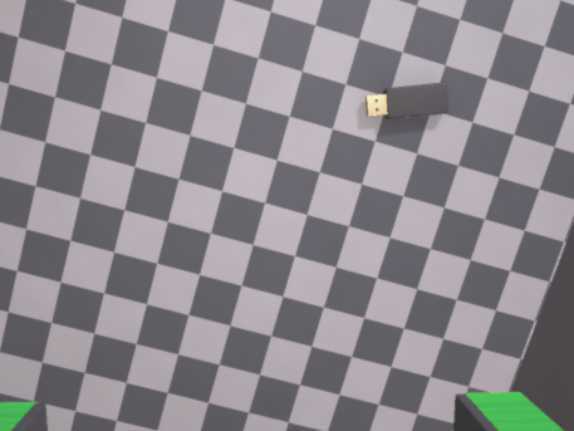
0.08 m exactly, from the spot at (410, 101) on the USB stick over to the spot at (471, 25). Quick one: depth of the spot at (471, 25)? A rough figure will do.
That's 0.36 m.
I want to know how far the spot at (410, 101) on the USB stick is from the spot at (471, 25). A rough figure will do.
From what you told me, 0.08 m.
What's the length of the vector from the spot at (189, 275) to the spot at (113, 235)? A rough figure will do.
0.07 m
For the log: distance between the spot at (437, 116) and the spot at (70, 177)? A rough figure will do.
Straight line: 0.31 m.
